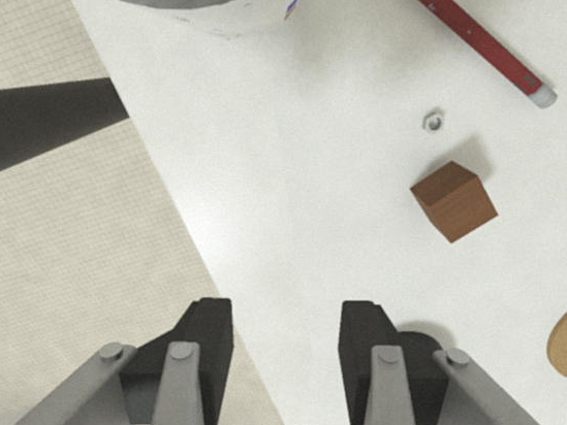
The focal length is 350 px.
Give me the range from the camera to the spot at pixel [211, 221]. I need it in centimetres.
Somewhere near 20.6 cm.

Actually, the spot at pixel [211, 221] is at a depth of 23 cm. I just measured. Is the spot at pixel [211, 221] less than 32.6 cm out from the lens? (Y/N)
Y

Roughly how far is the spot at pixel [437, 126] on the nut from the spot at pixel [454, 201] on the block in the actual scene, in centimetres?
Straight line: 4.7 cm.

